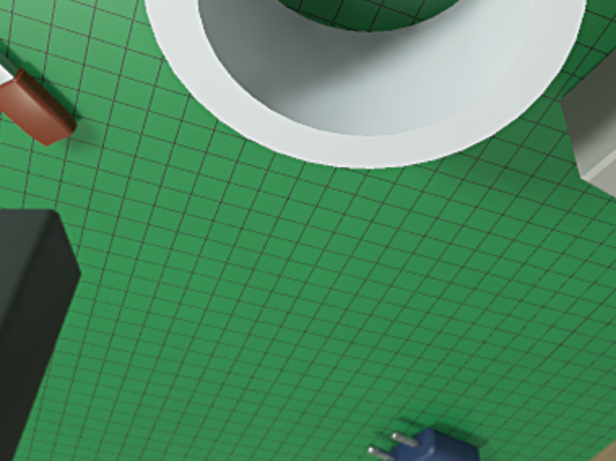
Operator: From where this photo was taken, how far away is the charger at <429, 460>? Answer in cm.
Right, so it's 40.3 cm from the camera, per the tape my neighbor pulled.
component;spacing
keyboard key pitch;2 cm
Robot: 40.3 cm
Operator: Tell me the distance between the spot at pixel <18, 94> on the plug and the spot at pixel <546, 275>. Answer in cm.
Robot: 20.6 cm
